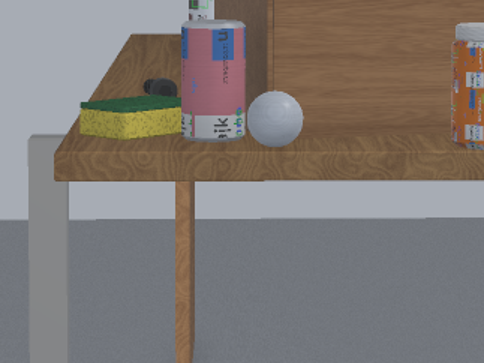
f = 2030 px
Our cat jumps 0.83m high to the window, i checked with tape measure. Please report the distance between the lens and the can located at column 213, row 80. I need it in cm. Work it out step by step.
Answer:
Real span ≈ 12.5 cm
Edge pixels: (213, 20), (213, 141)
Apparent span = 141 − 20 = 121 px
Distance = focal length × real span / apparent span = 2030 × 12.5 / 121 = 209.7 cm
